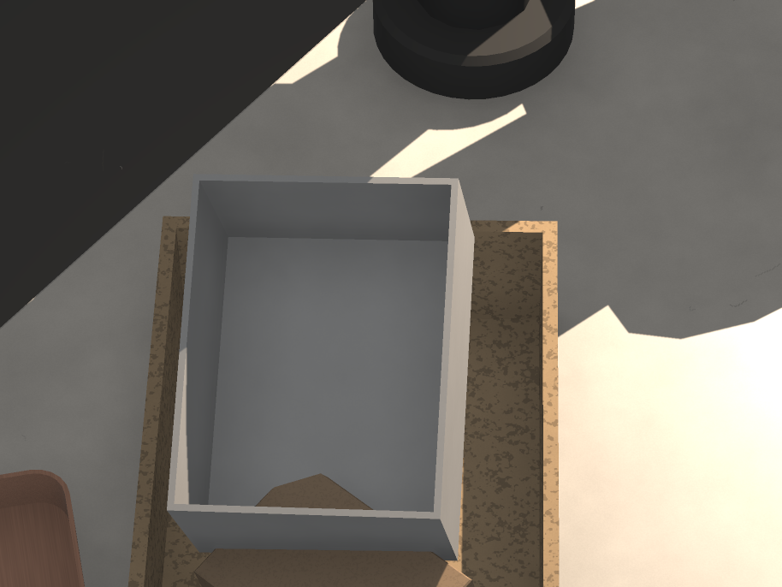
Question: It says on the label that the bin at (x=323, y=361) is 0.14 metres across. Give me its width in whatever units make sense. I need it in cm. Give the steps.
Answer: Actual size = 14.0 cm, as given
Answer: 14.0 cm
